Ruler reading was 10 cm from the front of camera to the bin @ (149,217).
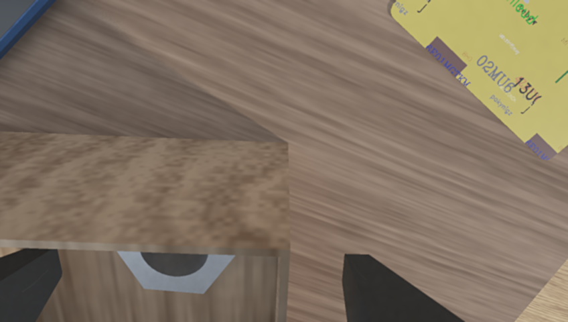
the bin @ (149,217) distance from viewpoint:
10 cm
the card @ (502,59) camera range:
13.9 cm
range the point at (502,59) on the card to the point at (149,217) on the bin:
12.6 cm
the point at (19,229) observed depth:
9.3 cm
